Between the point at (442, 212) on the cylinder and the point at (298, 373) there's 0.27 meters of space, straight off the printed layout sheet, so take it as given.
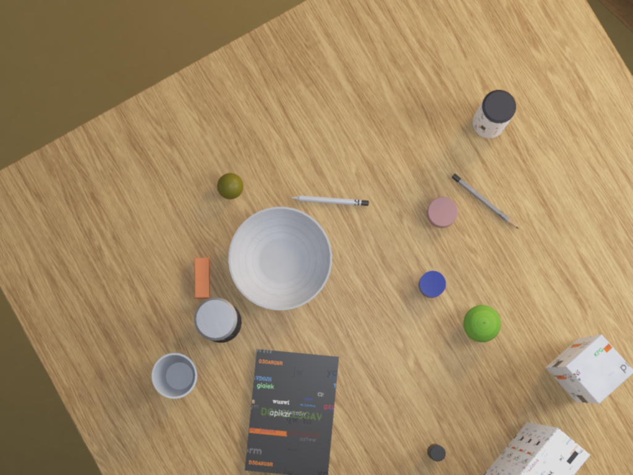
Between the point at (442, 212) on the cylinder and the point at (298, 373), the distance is 0.27 meters.
